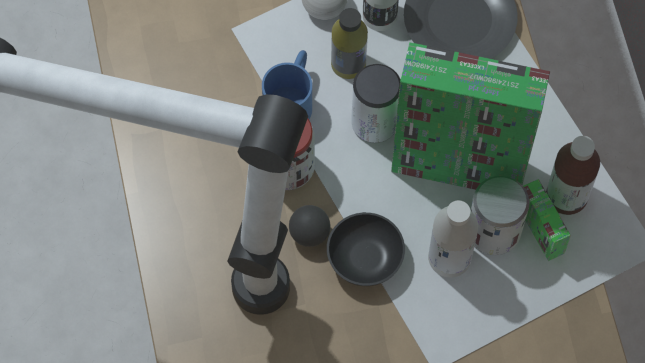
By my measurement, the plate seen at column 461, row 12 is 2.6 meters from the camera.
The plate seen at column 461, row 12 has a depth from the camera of 2.6 meters.
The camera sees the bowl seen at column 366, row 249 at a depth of 2.46 meters.
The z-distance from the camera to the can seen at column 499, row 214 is 2.37 meters.
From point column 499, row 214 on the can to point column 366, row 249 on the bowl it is 0.2 meters.
